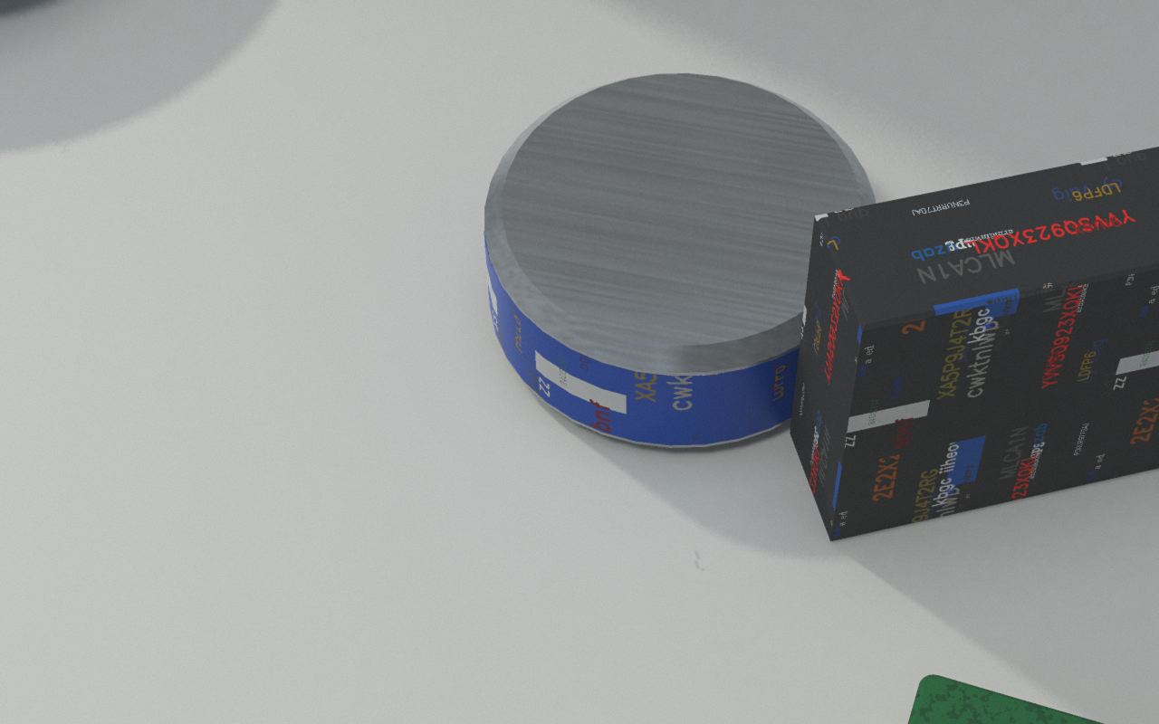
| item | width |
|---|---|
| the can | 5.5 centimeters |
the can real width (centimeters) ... 5.5
